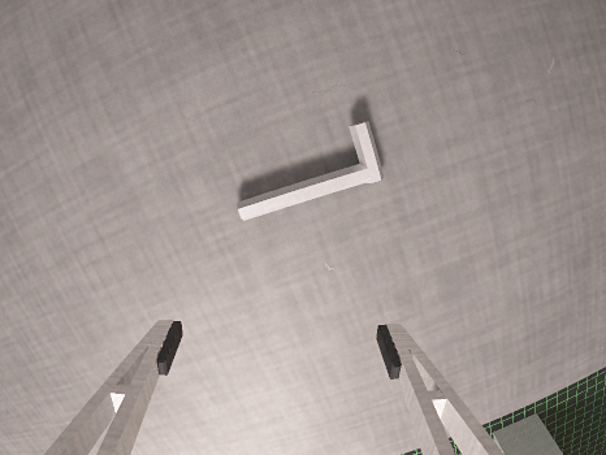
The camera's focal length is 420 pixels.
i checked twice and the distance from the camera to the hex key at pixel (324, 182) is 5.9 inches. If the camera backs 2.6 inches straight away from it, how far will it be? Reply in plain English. Going by the figure you gave, it's 8.5 inches.
